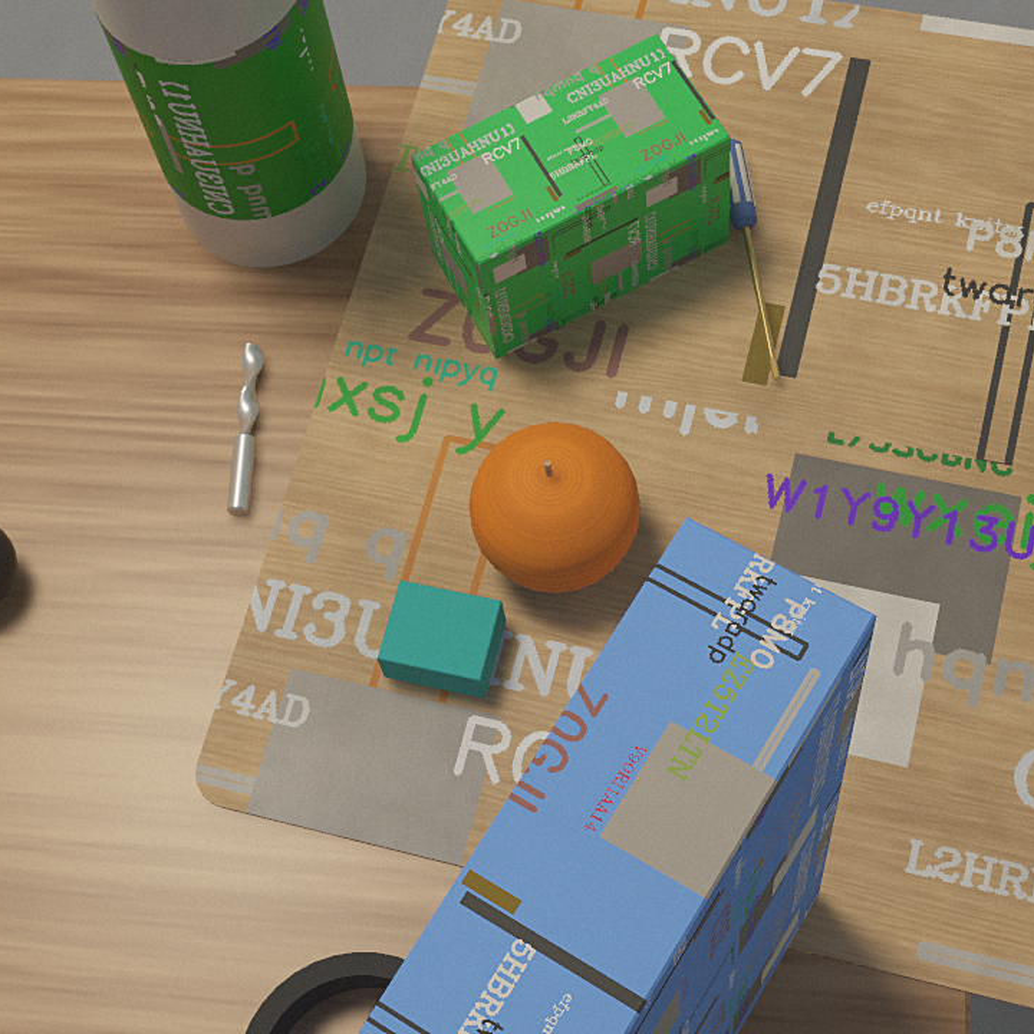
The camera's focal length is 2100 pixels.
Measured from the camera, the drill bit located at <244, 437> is 90.2 centimetres away.
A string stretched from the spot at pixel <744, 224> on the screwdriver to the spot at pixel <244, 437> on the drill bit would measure 23.6 centimetres.
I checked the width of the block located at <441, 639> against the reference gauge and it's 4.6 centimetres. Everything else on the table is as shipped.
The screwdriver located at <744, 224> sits 91.6 centimetres from the camera.
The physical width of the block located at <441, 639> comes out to 4.6 centimetres.
